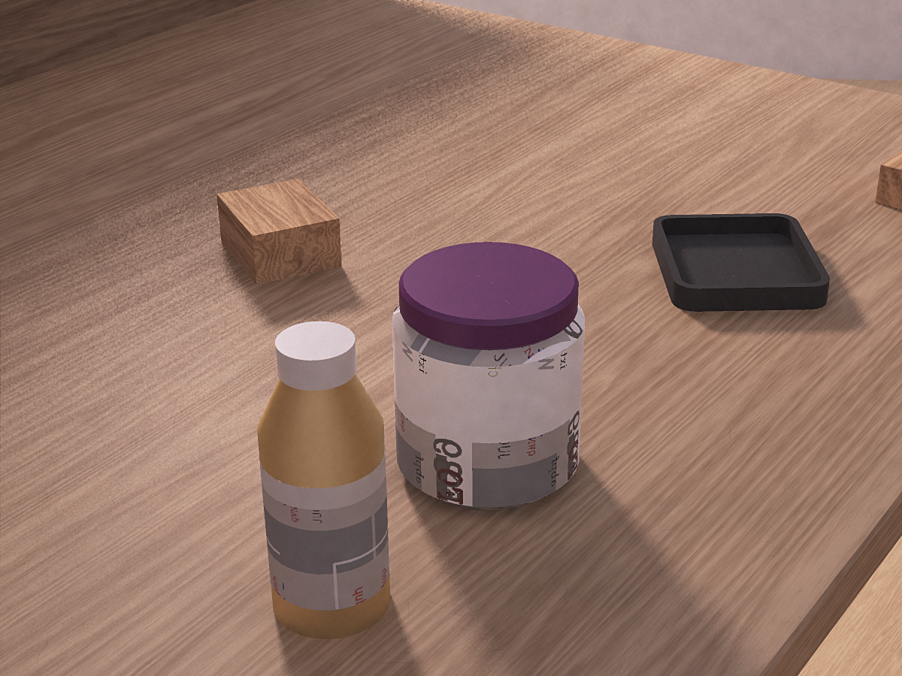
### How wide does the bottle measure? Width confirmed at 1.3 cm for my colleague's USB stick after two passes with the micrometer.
5 cm

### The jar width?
8 cm

